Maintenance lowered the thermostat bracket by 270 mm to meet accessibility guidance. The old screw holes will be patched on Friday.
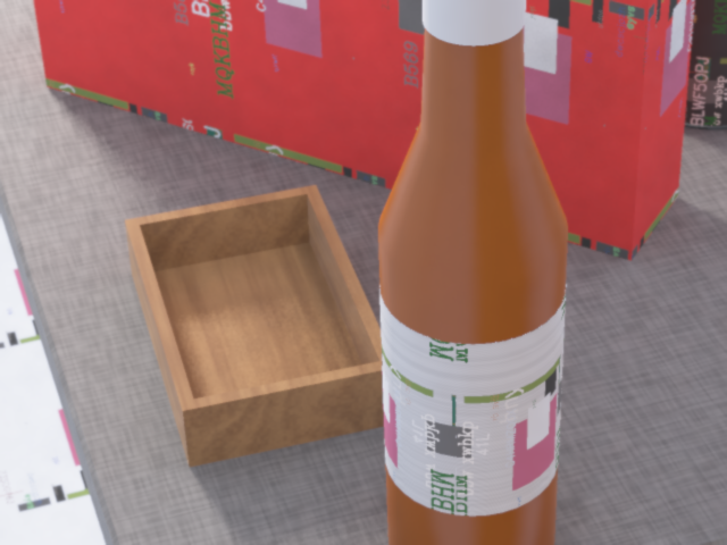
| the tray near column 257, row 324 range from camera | 793 mm |
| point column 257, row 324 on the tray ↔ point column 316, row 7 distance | 141 mm |
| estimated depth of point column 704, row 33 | 864 mm |
